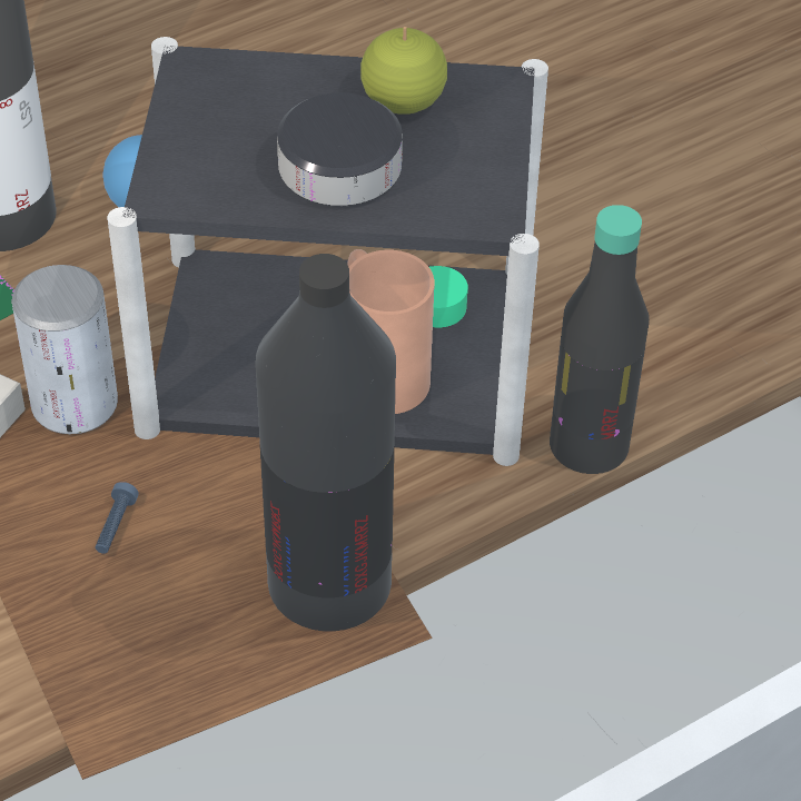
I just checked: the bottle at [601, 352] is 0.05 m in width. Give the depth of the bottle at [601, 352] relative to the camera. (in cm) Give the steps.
Physical size ≈ 5.0 cm (from the question)
Edge pixels: (562, 333), (644, 345)
Apparent size = sqrt((644 - 562)^2 + (345 - 333)^2) = 83 px
Focal length ≈ 2020 px
Distance from the camera = focal length * physical size / apparent size = 2020 * 5.0 / 83 = 121.7 cm
